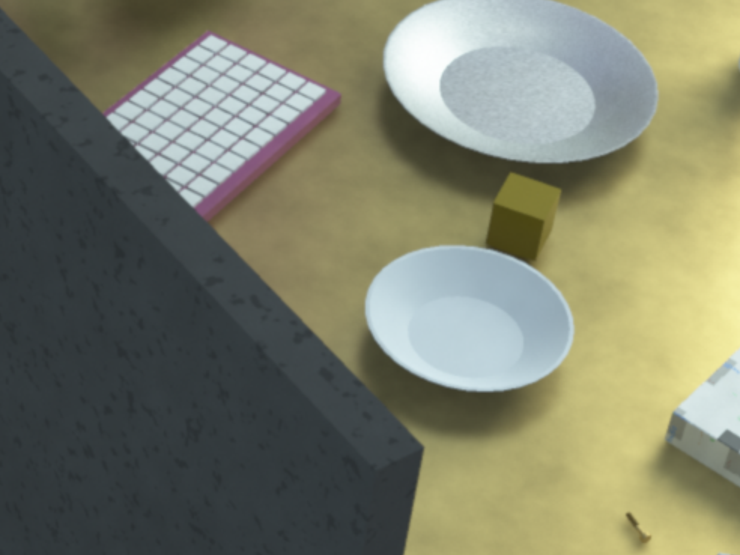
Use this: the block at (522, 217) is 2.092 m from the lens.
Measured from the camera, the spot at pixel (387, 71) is 2.269 m away.
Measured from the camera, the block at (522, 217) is 2.092 m away.
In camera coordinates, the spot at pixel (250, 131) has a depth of 2.19 m.
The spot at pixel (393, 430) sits 0.922 m from the camera.
